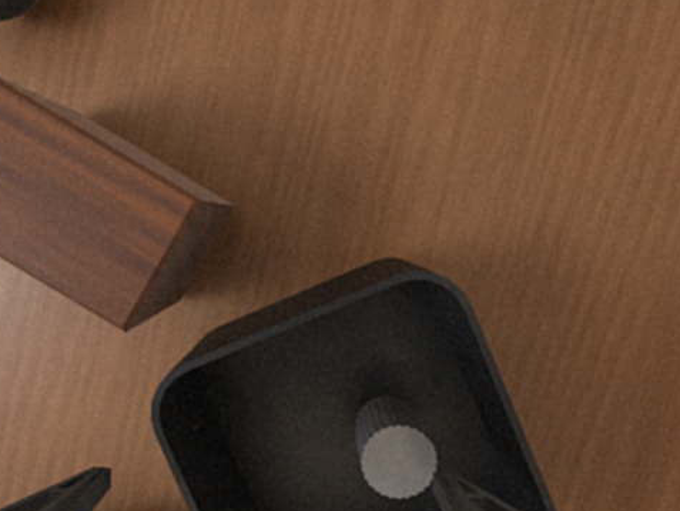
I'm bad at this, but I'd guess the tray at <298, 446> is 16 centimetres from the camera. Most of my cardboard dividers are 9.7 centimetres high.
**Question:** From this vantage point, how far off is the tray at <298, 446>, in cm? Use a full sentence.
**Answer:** The range from the camera to the tray at <298, 446> is 17.3 centimetres.

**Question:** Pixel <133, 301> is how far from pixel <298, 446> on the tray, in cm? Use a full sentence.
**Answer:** The straight-line distance between pixel <298, 446> on the tray and pixel <133, 301> is 8.6 centimetres.

